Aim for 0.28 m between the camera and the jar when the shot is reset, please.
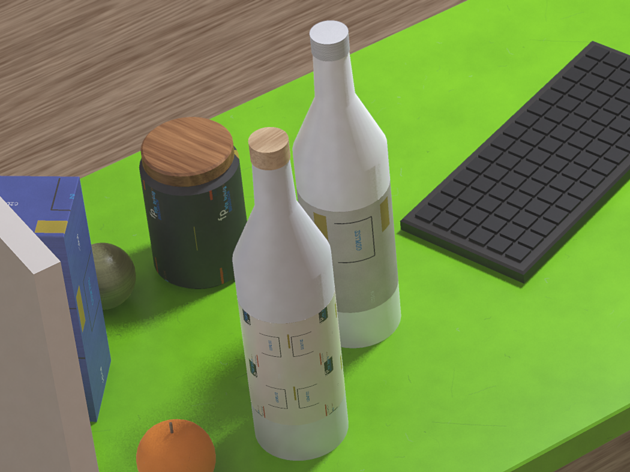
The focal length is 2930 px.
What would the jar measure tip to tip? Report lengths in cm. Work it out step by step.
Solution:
Depth: about 247.8 cm
Edge pixels: (182, 117), (206, 288)
Apparent span = sqrt((206 - 182)^2 + (288 - 117)^2) = 173 px
Physical span = depth * apparent span / focal length = 247.8 * 173 / 2930 = 14.6 cm
